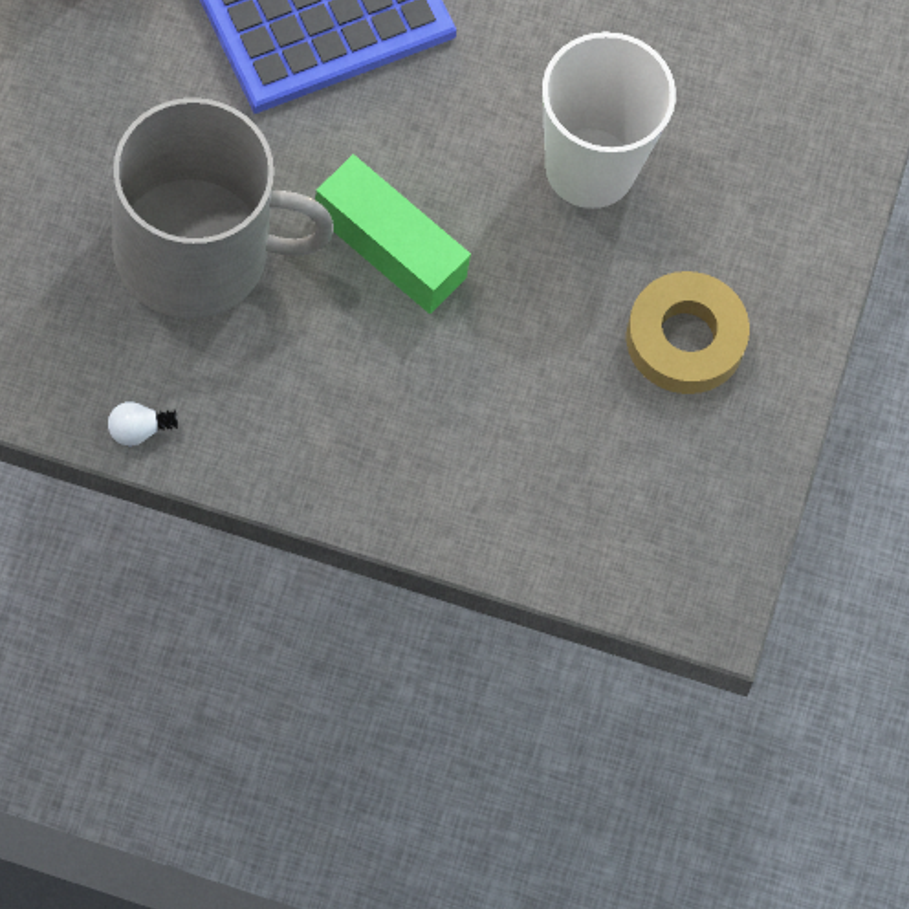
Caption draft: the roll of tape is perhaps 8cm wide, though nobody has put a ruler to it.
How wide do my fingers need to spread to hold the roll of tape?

about 7cm

